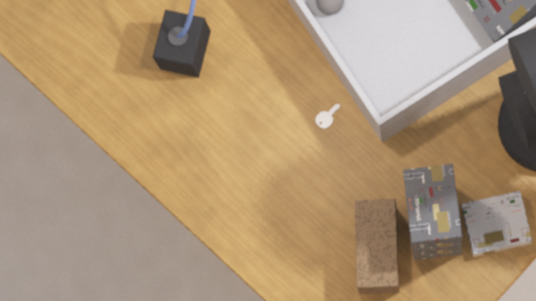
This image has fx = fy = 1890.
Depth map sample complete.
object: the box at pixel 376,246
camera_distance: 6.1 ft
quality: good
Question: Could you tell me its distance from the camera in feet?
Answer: 6.1 ft

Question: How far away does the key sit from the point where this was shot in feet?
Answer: Roughly 6.4 ft

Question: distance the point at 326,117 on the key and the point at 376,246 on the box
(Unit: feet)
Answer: Roughly 0.5 ft

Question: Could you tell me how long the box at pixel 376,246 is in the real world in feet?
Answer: Roughly 0.3 ft

